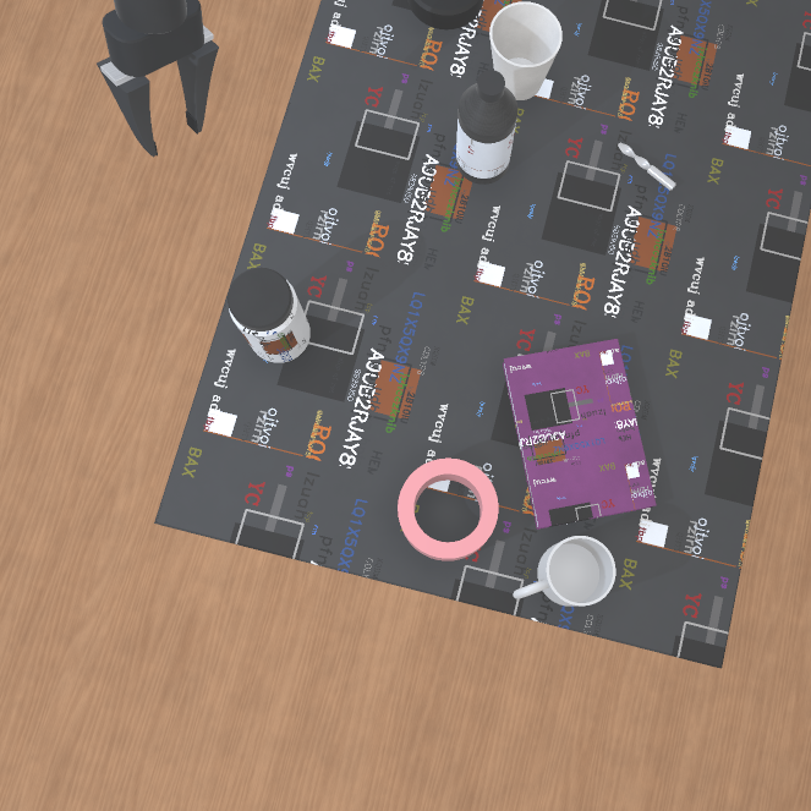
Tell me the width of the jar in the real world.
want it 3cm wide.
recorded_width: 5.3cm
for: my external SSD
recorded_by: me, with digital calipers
Approximately 7cm.
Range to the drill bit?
Approximately 108cm.
